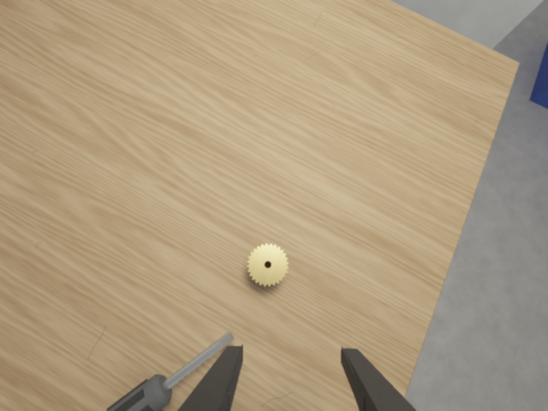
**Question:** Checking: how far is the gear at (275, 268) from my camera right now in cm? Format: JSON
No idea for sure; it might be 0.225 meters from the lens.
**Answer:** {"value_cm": 20.6}

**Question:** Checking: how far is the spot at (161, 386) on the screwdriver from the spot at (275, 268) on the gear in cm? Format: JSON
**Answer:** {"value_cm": 11.6}

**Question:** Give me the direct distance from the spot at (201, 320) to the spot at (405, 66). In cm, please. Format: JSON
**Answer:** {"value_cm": 34.4}

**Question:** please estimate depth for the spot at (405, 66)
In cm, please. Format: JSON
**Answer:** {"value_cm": 29.8}

